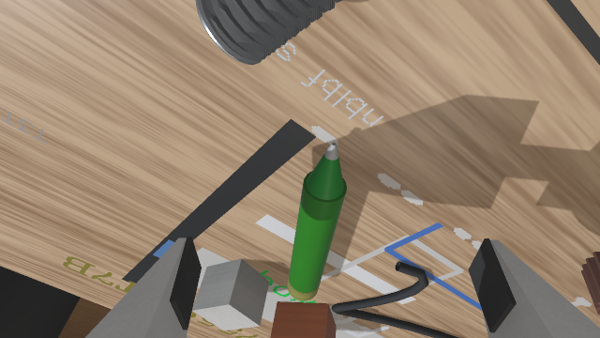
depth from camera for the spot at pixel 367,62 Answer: 0.113 m
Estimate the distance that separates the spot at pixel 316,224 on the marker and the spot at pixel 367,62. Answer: 0.063 m
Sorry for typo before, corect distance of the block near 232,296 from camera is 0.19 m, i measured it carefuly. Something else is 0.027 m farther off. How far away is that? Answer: 0.217 m
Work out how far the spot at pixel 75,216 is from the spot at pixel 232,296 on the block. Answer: 0.089 m
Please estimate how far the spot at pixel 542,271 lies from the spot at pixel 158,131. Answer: 0.174 m
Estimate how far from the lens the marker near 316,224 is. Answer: 0.146 m
